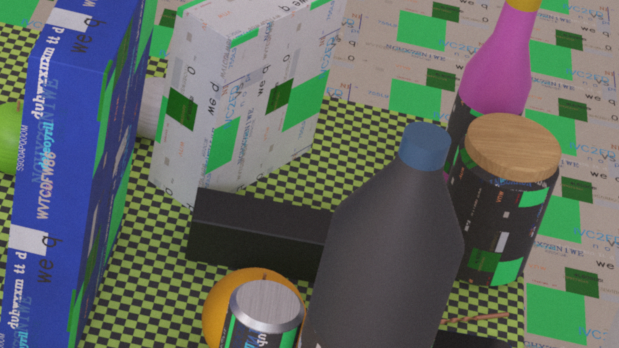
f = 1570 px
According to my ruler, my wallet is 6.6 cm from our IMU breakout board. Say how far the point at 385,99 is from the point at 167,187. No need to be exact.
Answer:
140 cm
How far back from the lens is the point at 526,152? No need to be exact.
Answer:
130 cm
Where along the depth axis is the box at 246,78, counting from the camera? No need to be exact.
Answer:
130 cm
